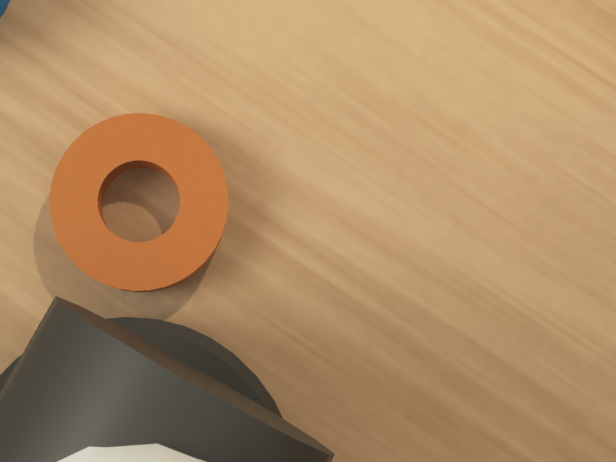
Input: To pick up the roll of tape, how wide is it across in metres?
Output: 0.069 m wide.
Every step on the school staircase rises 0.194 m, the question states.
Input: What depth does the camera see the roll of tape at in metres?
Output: The roll of tape sits about 0.396 m away.
